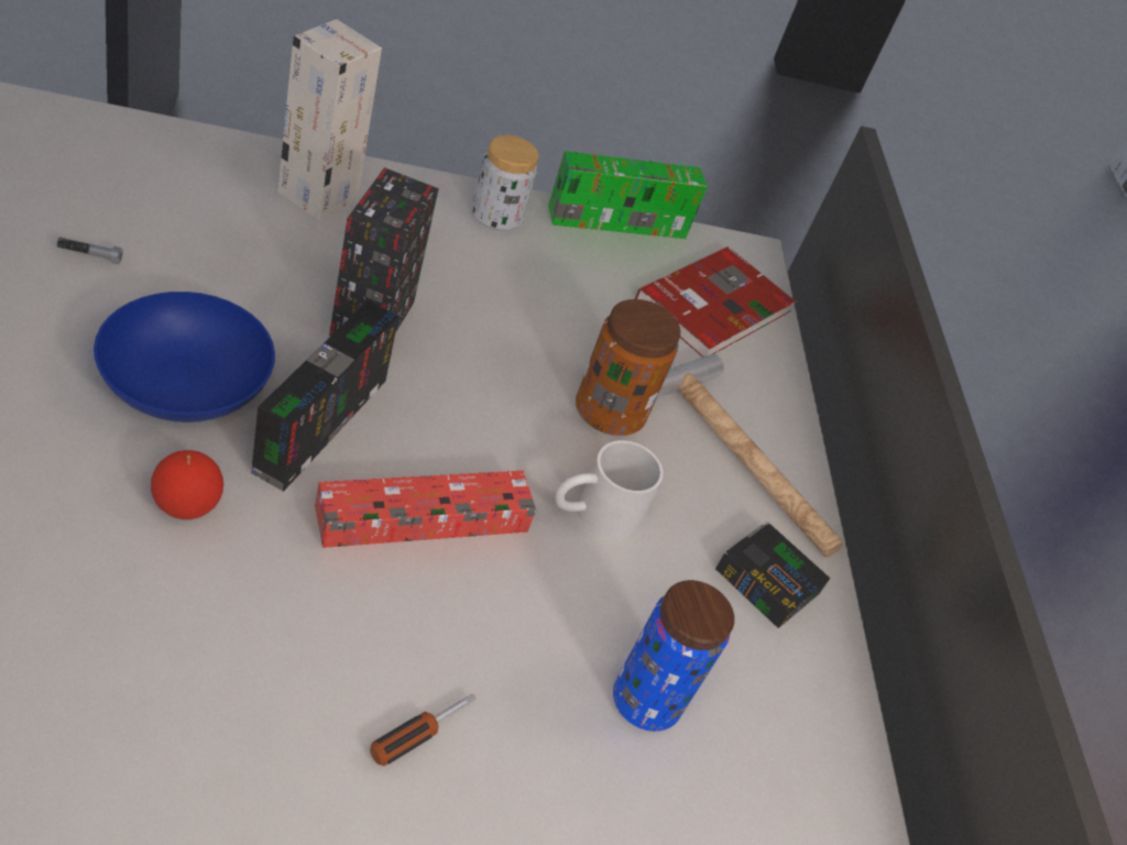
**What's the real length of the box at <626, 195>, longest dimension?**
Roughly 18.9cm.

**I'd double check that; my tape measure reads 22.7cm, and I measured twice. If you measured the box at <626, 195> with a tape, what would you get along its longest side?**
It's 22.7cm long.

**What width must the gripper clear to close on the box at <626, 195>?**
11cm

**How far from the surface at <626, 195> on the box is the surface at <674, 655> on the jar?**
I get 85.5cm.

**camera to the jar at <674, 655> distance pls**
It's 118.2cm away.

